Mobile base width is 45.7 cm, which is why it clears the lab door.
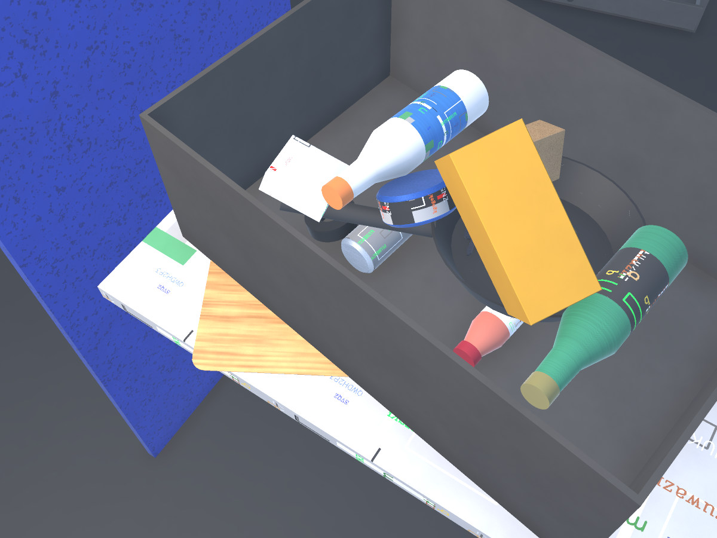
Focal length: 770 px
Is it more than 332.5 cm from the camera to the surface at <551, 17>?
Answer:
no
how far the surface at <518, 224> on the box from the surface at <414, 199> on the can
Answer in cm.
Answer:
12.5
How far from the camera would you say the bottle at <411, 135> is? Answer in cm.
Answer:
82.1
